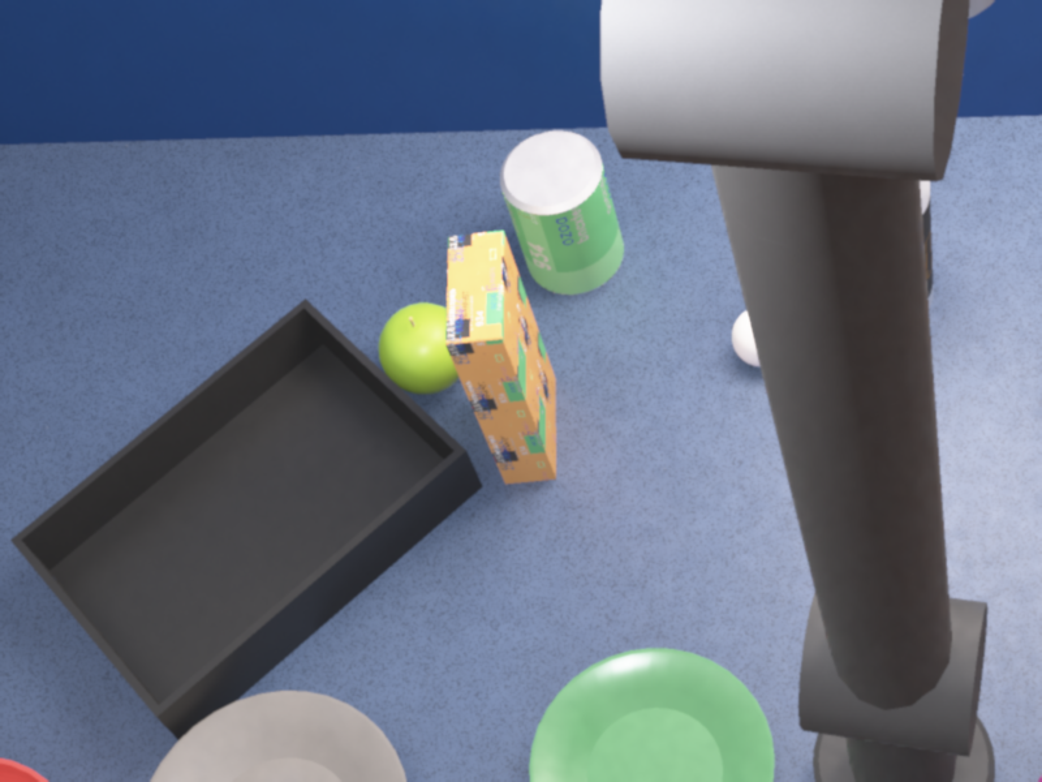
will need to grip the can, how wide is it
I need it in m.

Approximately 0.07m

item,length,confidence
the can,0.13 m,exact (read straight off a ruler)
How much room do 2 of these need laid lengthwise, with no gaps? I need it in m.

0.26m

